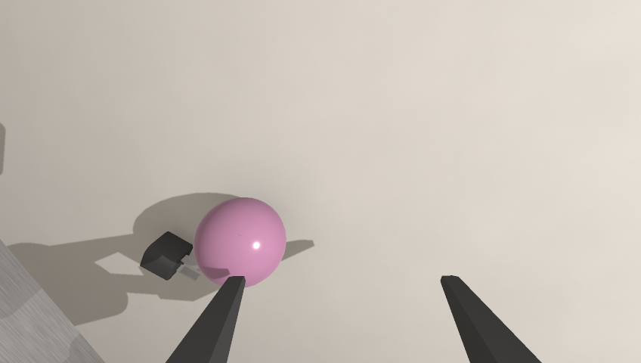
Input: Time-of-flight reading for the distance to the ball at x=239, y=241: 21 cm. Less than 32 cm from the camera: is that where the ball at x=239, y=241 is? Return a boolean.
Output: True
